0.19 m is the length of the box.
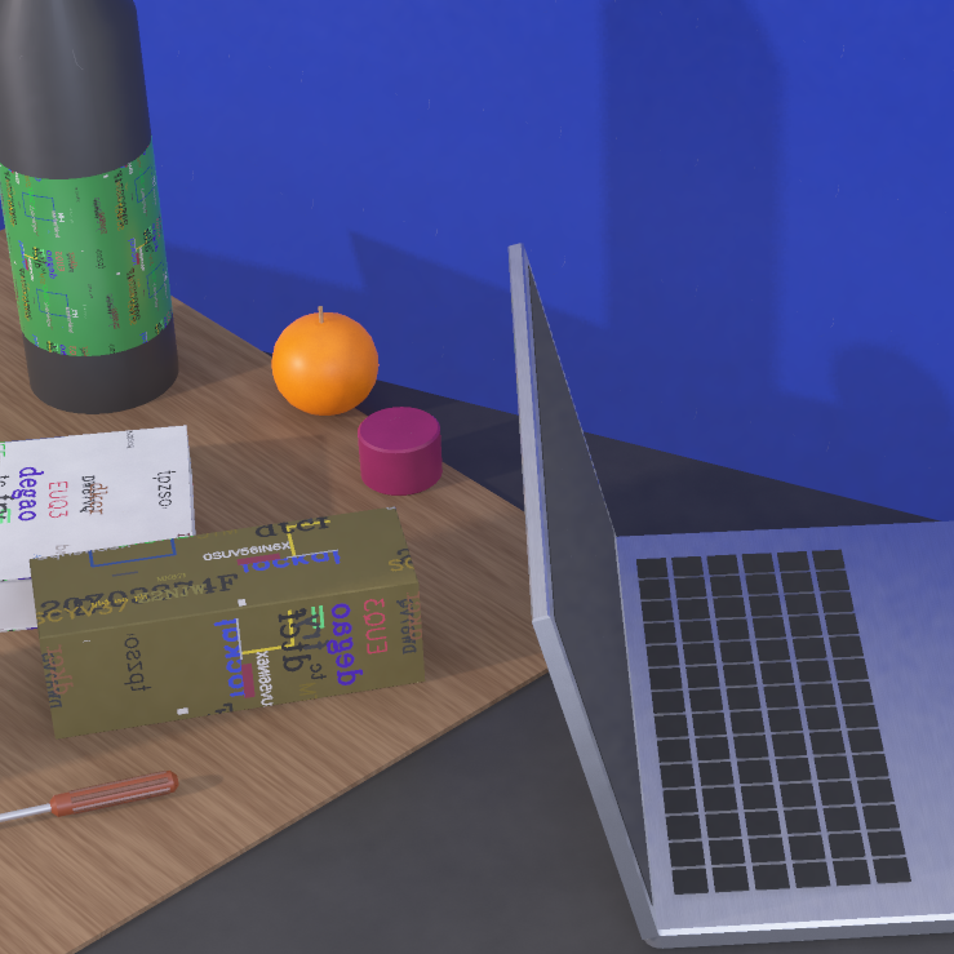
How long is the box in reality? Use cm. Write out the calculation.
Actual size = 19.0 cm (your figure)
Answer: 19.0 cm
